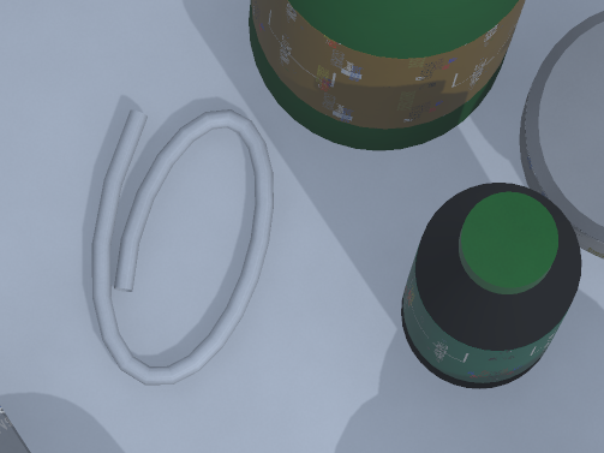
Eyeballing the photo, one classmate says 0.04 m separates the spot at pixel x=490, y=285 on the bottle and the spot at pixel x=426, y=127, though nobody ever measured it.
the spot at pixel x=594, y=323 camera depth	1.78 m
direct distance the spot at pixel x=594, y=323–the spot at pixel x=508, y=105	0.08 m
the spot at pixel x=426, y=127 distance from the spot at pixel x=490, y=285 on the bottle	0.13 m
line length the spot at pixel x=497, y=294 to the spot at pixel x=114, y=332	0.17 m
